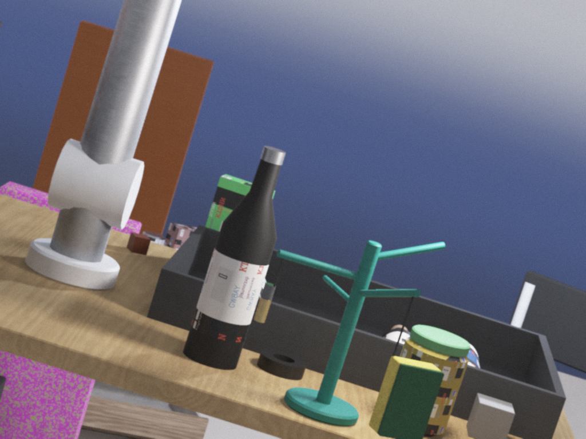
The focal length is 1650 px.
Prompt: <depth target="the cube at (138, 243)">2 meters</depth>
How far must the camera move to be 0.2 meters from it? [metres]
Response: Going by the figure you gave, it's 1.8 meters.

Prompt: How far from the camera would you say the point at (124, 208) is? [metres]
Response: Depth: 1.7 meters.

